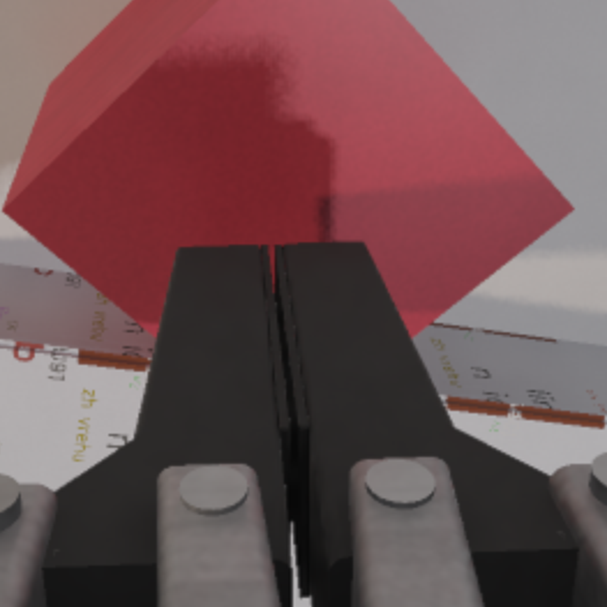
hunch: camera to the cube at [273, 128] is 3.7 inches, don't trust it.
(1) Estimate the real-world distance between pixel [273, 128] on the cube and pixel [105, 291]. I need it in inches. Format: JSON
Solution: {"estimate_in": 1.2}
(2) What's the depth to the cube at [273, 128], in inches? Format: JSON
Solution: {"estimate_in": 4.4}
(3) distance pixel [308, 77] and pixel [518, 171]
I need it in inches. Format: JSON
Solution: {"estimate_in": 1.2}
